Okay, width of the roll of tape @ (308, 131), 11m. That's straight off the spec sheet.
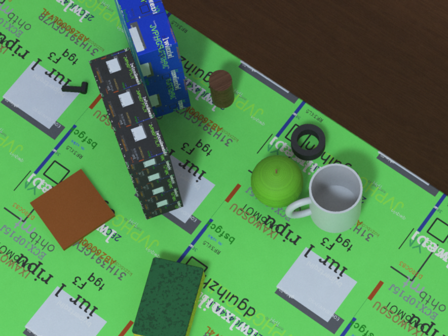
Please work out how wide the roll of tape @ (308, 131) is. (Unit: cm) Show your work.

11m can't be right, so I'll go by the picture.
Depth ~ 200.2 cm
Opposite edges: (291, 142), (325, 142)
Apparent span = 325 - 291 = 34 px
Focal length ~ 1390 px
Real span = depth * apparent span / focal length = 200.2 * 34 / 1390 = 4.9 cm
